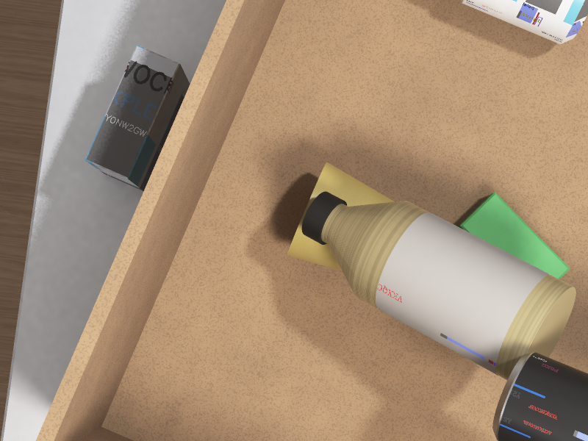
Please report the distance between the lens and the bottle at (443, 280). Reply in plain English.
Its depth is about 33.6 in.
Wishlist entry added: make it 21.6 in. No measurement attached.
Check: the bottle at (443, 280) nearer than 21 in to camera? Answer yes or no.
no
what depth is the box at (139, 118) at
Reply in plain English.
35.8 in from the camera.
